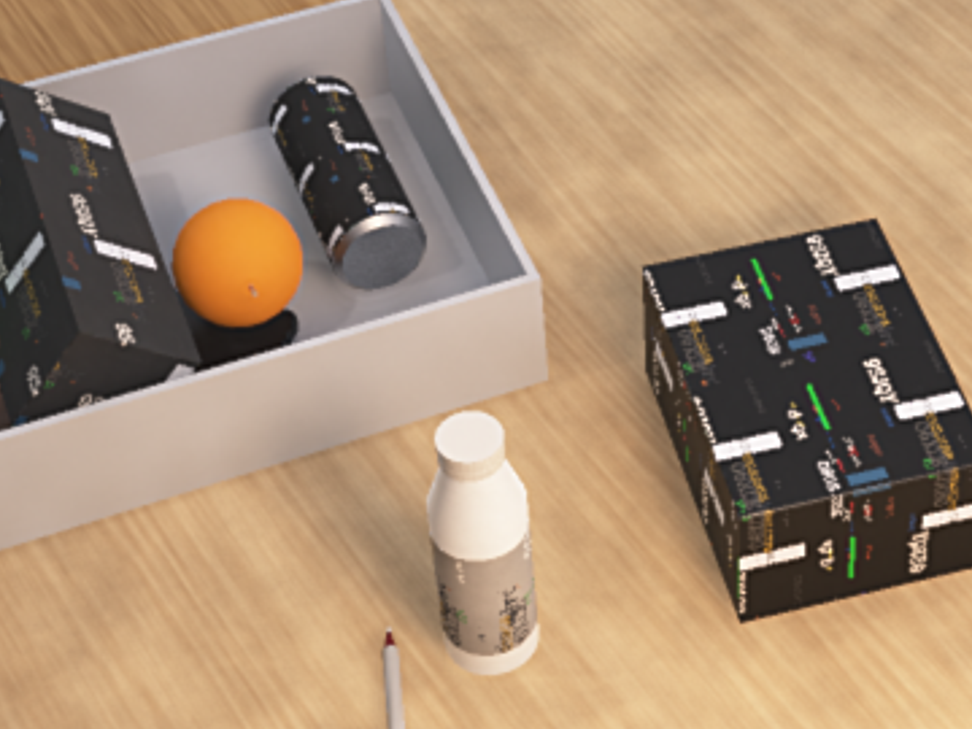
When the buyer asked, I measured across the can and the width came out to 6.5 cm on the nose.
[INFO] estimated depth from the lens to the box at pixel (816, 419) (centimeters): 152.4
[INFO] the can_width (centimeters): 6.5
